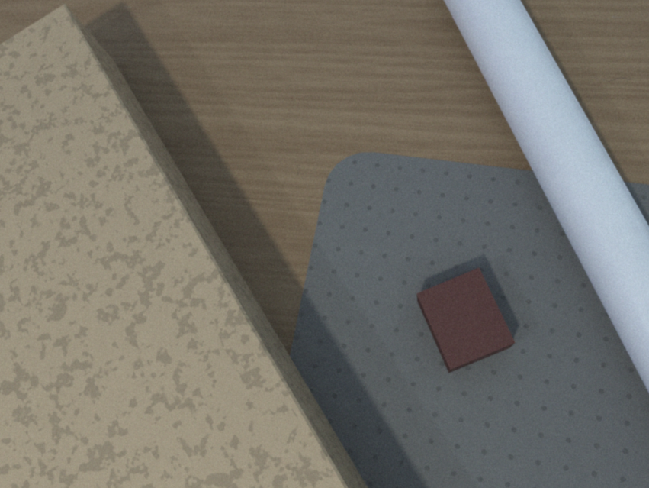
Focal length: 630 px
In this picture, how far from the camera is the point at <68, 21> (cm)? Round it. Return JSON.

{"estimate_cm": 24}

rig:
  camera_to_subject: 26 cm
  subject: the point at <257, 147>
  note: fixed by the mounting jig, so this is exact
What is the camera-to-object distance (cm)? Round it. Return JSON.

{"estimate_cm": 26}

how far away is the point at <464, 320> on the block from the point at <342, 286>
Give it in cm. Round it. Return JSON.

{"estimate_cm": 5}

